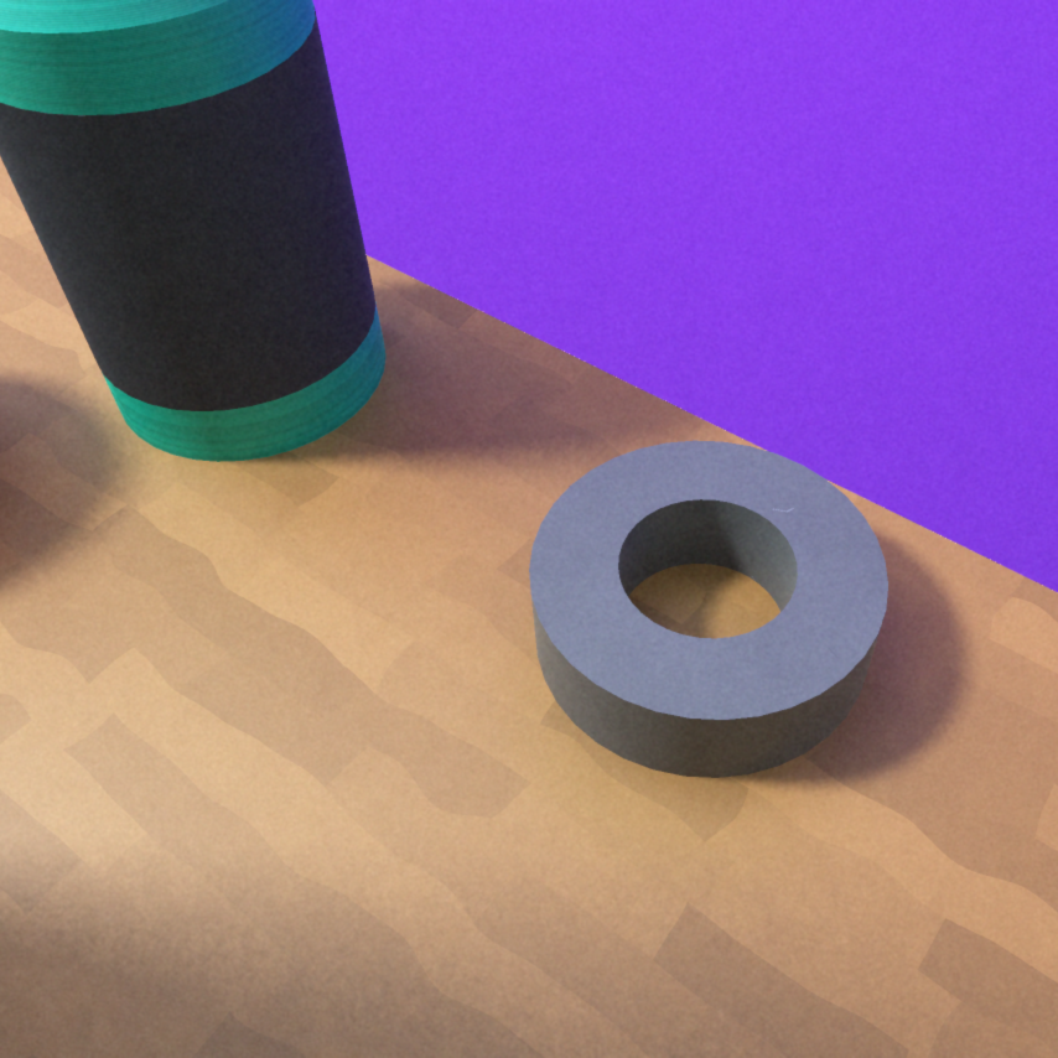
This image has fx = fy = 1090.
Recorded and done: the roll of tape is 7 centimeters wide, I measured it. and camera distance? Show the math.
Real span = 7.0 cm (given)
Endpoints: (533, 609), (885, 609)
Span in pixels = 885 - 533 = 352 px
Depth = focal length × real span / span in pixels = 1090 × 7.0 / 352 = 21.7 cm
